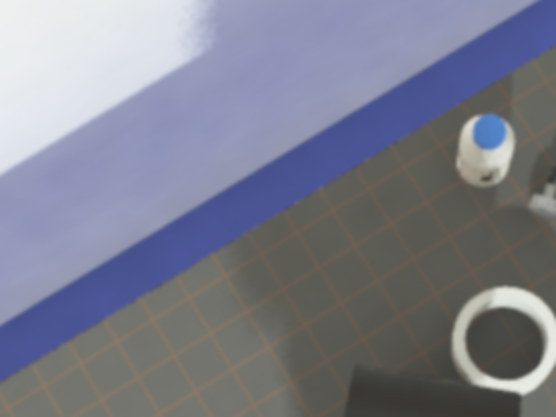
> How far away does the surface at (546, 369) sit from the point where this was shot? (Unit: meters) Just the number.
1.6
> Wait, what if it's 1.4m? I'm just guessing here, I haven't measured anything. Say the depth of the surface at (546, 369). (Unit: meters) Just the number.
1.6
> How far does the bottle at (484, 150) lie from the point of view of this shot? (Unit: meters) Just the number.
1.6
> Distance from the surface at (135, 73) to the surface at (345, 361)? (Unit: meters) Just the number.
0.4
